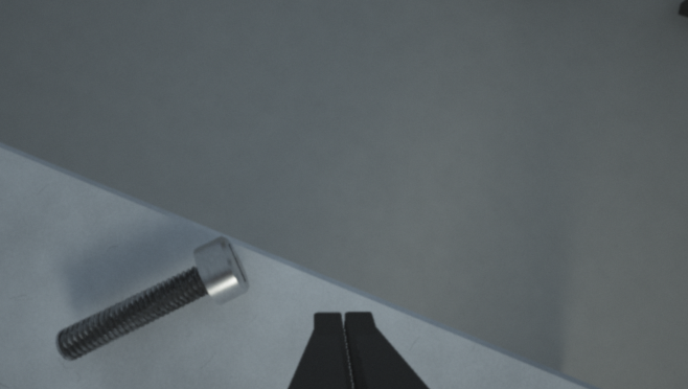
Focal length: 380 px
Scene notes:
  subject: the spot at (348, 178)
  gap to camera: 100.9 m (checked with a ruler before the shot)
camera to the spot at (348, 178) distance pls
About 100.9 centimeters, going by the photo. Is 100.9 m a typo?

